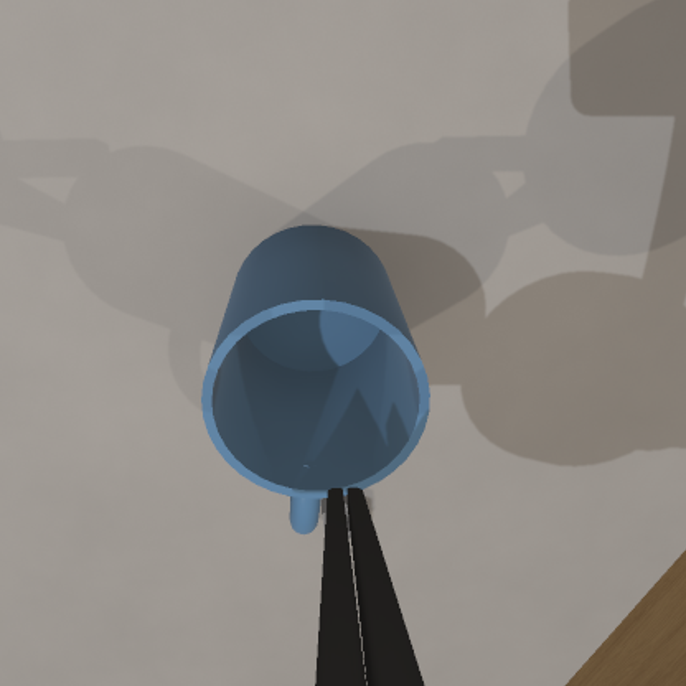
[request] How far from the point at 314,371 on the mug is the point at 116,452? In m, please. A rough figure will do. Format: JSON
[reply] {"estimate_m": 0.1}
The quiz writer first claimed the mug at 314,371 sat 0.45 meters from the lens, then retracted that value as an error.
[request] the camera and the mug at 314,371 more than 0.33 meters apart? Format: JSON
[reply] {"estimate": false}
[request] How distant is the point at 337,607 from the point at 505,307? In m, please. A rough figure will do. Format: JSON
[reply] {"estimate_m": 0.17}
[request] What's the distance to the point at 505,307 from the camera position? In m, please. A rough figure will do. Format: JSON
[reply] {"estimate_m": 0.26}
